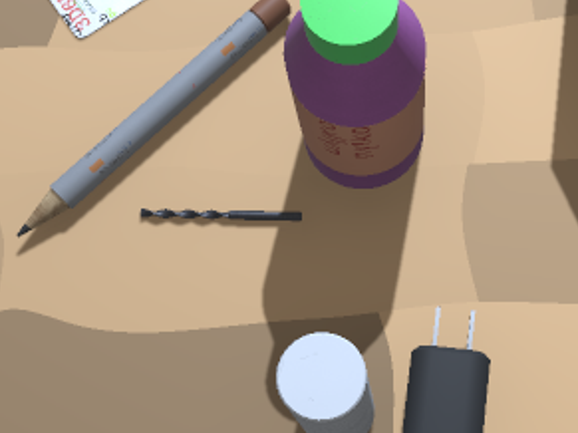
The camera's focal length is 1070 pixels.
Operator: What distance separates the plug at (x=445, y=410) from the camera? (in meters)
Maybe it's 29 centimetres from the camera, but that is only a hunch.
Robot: 0.364 m
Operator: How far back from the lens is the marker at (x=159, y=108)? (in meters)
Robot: 0.428 m
